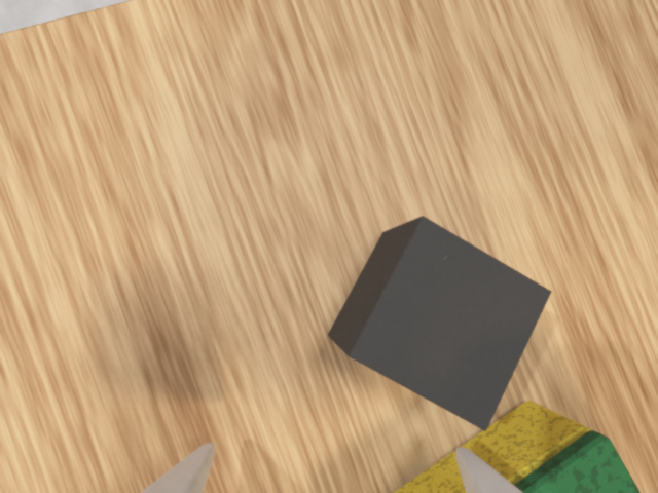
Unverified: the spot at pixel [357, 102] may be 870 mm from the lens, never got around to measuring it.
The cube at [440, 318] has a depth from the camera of 112 mm.
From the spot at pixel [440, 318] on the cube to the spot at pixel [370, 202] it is 57 mm.
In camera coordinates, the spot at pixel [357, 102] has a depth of 157 mm.
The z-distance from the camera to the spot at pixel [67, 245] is 140 mm.
